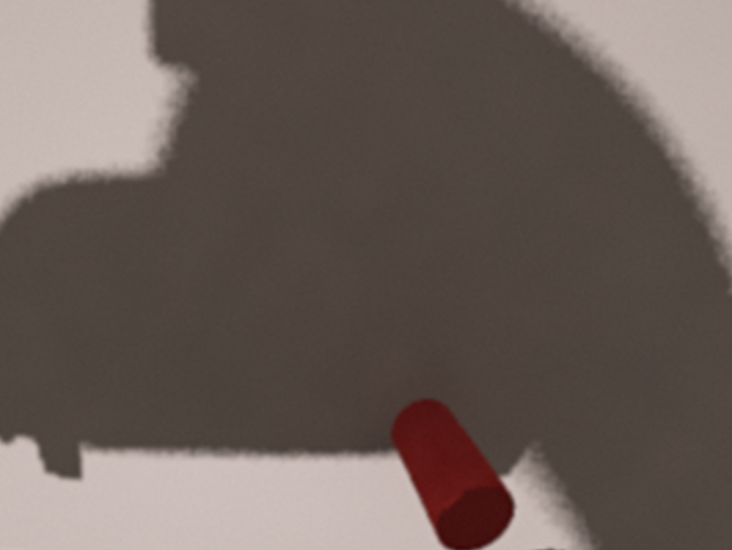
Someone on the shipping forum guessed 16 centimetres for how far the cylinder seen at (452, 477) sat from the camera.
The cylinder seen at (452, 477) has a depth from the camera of 10.2 centimetres.
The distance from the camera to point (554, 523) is 15.7 centimetres.
